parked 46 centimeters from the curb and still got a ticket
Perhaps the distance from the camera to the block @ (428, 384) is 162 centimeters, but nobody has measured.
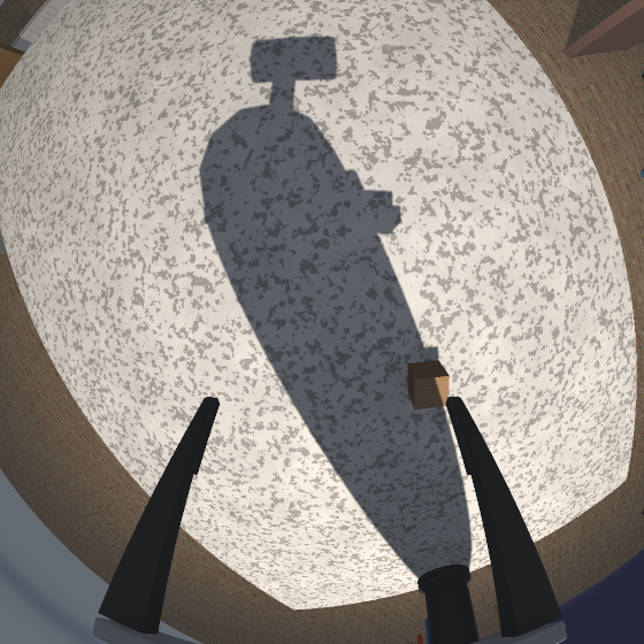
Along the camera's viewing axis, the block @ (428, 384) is 22 centimeters out.
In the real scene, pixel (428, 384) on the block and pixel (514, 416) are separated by 13 centimeters, point to point.
